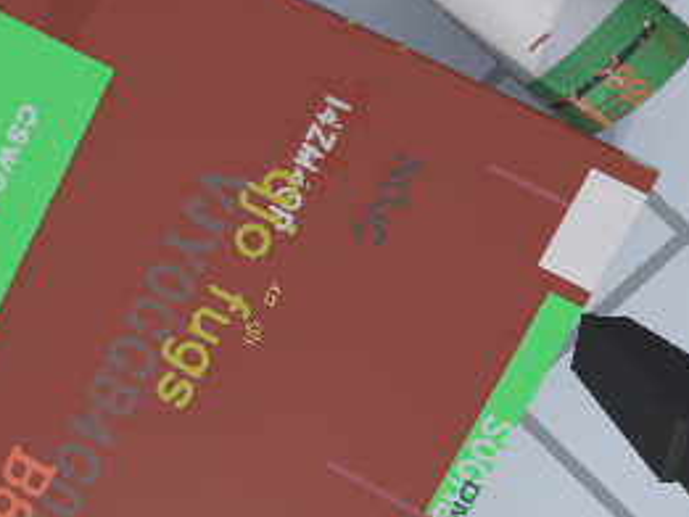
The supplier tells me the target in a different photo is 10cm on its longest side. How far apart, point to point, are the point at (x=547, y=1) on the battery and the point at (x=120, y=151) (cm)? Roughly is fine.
8
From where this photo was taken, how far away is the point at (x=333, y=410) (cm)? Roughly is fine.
14
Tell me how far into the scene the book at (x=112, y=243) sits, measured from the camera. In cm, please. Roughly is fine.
13
